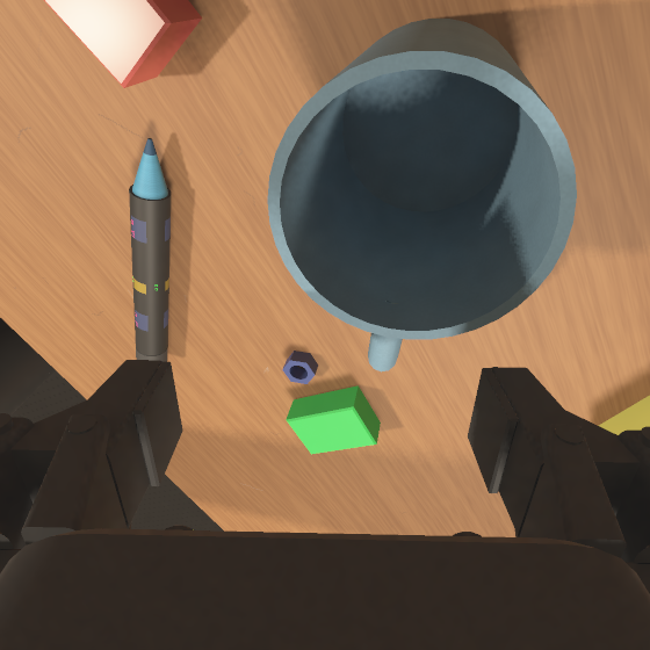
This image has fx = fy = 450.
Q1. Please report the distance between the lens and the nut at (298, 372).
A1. Approximately 0.255 metres.

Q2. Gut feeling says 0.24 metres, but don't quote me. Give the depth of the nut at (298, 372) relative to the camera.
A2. Roughly 0.255 metres from the viewpoint.

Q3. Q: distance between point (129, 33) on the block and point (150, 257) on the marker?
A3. Roughly 0.092 metres in a straight line.

